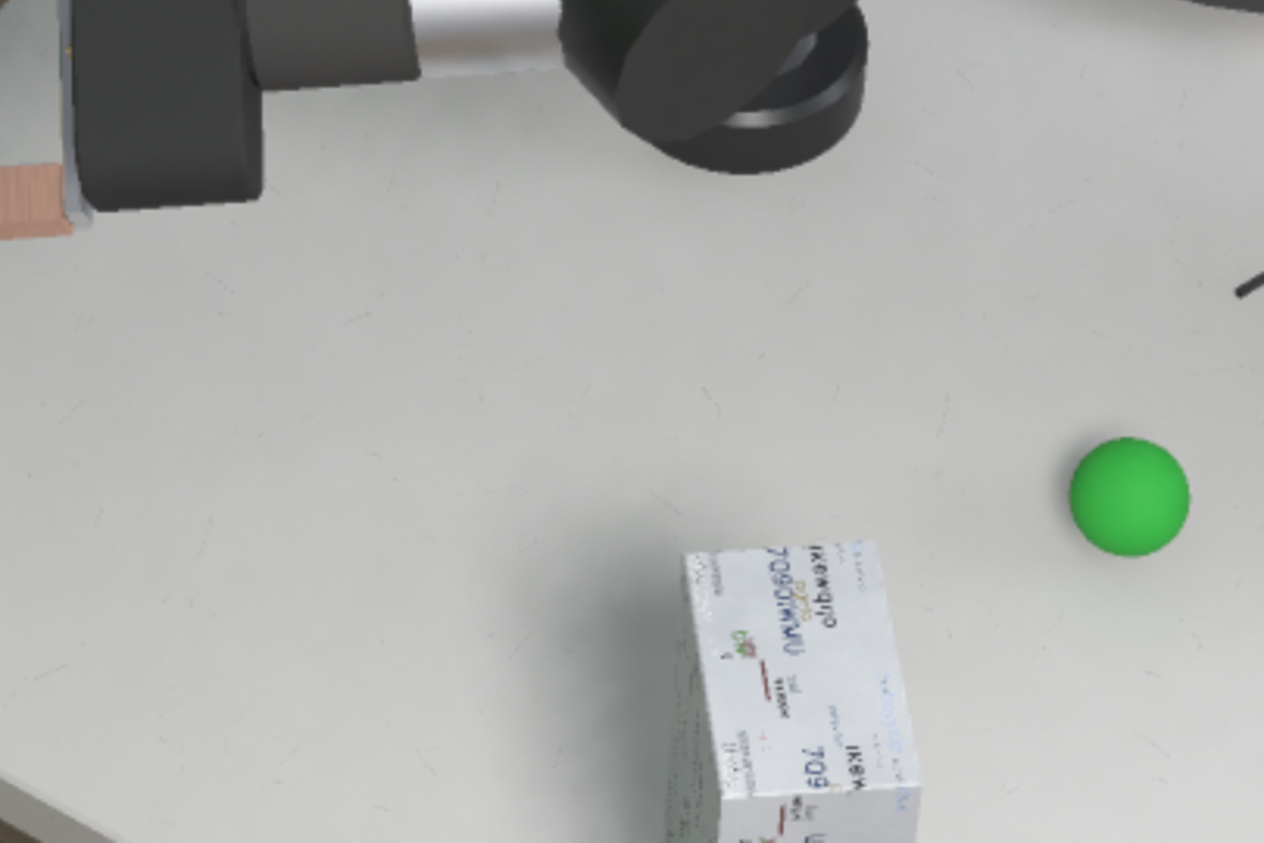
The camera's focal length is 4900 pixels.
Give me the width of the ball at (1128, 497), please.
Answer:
0.04 m
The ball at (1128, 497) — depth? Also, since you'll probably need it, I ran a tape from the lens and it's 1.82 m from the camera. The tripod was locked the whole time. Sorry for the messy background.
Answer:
1.82 m
